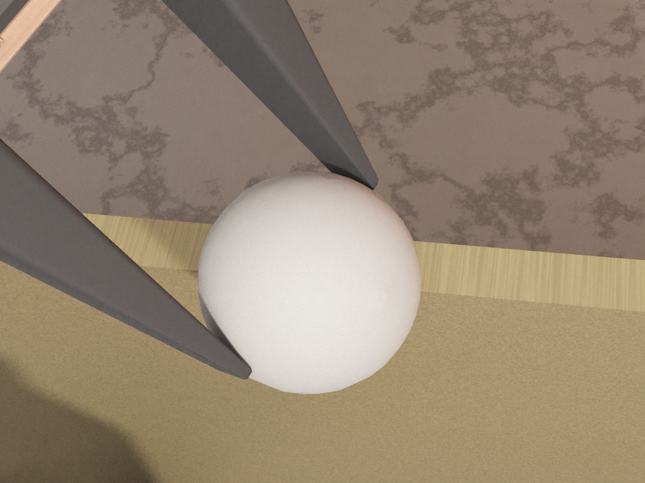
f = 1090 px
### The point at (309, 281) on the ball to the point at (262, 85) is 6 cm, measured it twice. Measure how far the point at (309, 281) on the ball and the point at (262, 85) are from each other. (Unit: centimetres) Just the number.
6

